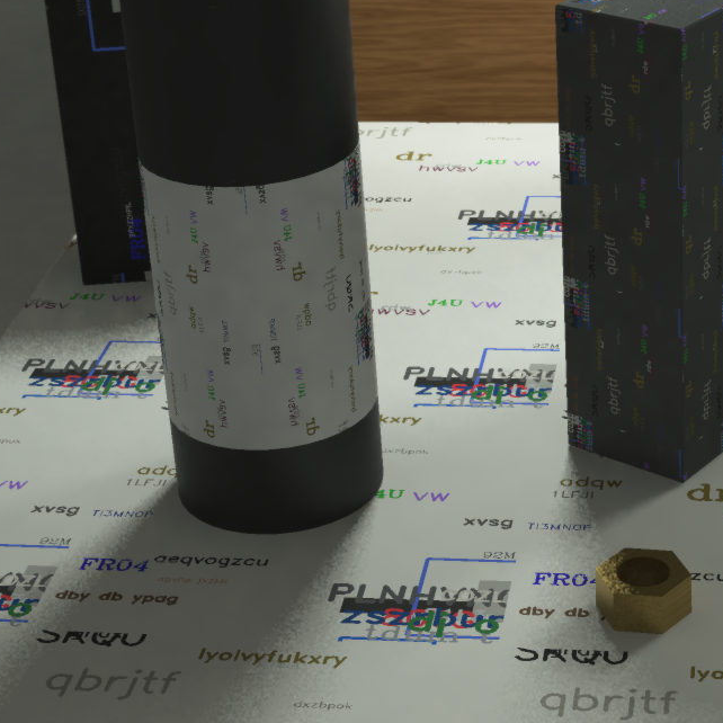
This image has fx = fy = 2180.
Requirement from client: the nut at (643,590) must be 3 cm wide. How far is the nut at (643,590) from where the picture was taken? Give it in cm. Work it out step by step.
Real size: about 3.6 cm
Edges: (596, 590), (690, 590)
Size in pixels = 690 - 596 = 94 px
Depth = focal length * real size / size in pixels = 2180 * 3.6 / 94 = 83.5 cm
